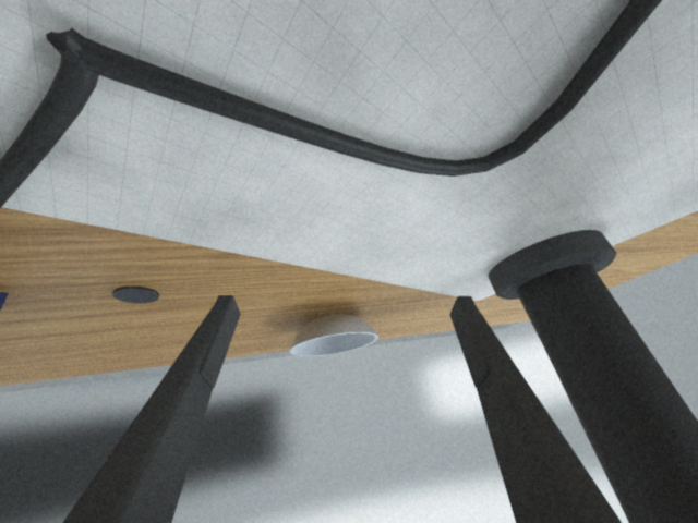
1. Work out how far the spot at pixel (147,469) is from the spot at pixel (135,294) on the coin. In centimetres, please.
About 14.2 centimetres
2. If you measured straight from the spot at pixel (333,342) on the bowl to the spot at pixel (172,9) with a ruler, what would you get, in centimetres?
About 29.7 centimetres
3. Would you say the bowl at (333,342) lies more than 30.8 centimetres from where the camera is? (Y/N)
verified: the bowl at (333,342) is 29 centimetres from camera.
N
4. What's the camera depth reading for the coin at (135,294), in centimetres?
About 15.5 centimetres
